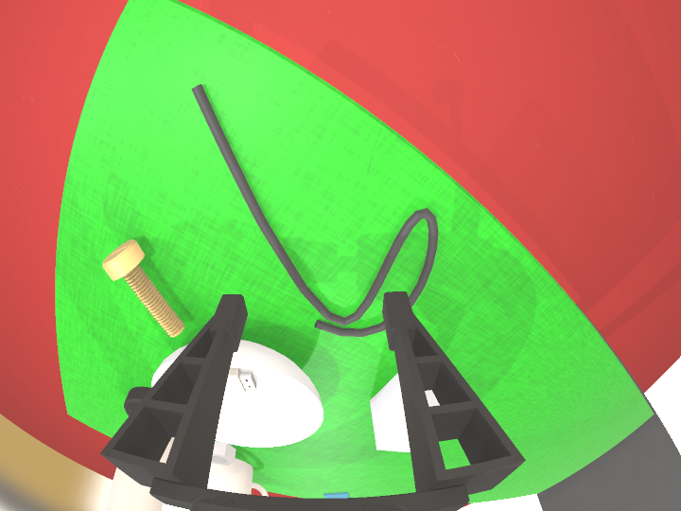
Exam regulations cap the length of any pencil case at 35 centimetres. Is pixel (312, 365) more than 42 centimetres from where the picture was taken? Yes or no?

No

